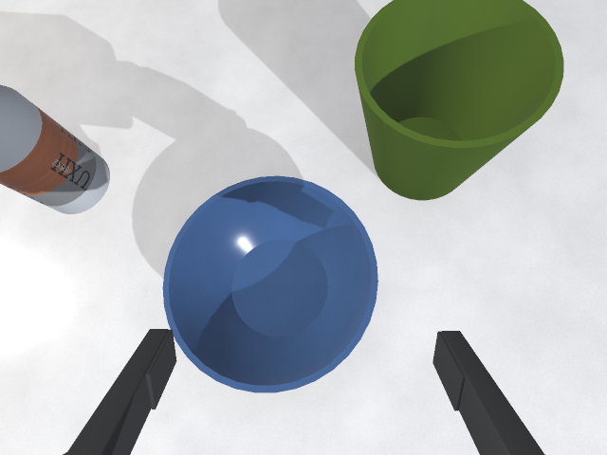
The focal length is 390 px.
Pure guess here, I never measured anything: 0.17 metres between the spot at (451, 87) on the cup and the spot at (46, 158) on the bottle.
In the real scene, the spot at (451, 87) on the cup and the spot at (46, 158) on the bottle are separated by 0.22 metres, point to point.
